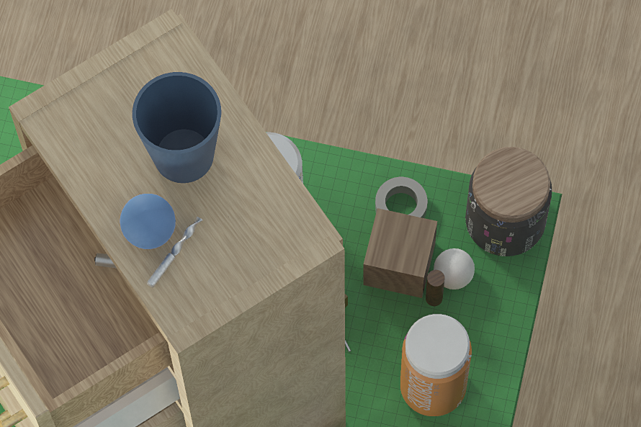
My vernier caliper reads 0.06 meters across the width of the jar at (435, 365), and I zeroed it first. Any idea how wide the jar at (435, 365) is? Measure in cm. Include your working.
Real size ≈ 6.0 cm (given)
No estimate is needed, so the answer is 6.0 cm.
